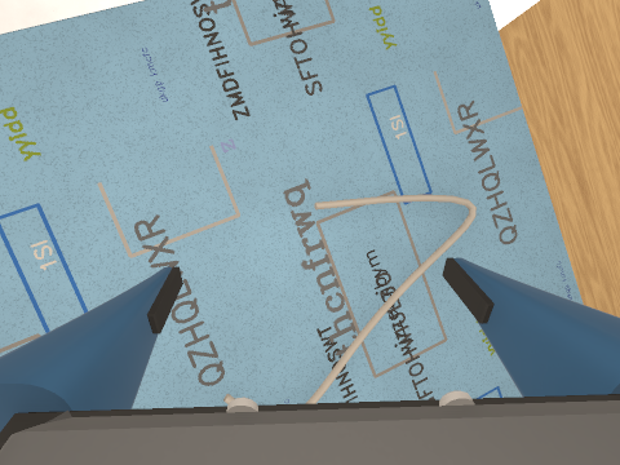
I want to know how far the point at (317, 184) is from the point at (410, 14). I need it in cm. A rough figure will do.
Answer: 14 cm
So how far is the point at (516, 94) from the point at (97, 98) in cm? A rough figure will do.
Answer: 29 cm
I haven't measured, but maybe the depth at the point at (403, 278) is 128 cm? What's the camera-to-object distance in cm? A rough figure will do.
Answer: 22 cm
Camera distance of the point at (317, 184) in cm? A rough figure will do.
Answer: 21 cm
